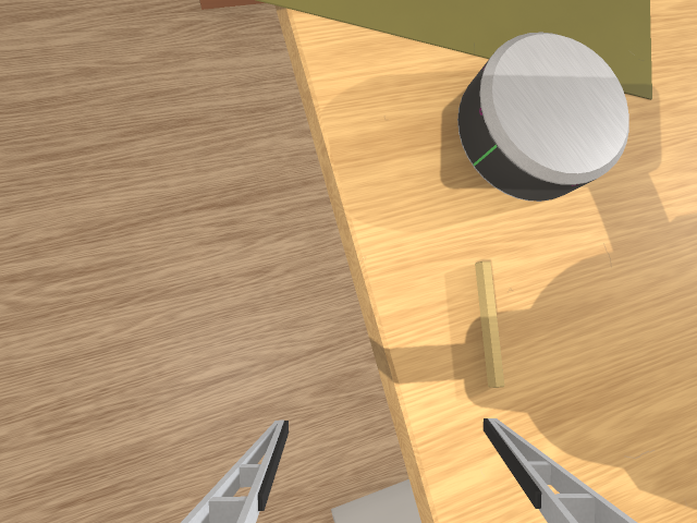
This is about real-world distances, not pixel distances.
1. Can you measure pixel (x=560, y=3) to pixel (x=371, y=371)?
738 millimeters
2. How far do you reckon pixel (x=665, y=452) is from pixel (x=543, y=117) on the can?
190 millimeters
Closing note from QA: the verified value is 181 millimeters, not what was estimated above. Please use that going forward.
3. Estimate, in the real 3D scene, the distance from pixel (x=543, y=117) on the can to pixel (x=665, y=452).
181 millimeters
